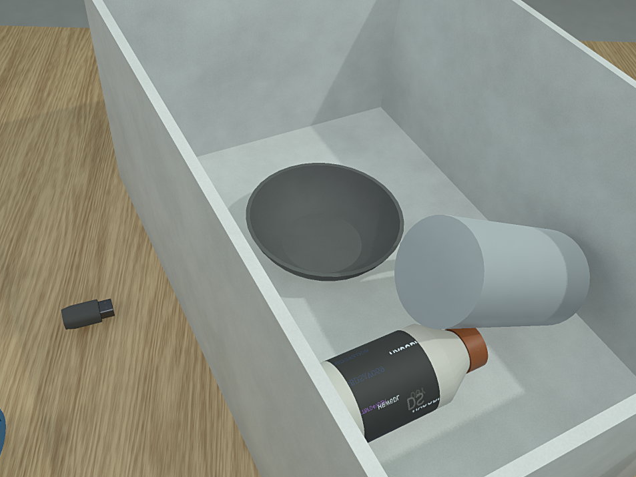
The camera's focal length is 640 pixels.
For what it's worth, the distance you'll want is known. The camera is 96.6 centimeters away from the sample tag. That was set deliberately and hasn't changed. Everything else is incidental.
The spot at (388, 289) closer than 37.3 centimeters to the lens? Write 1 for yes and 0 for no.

0

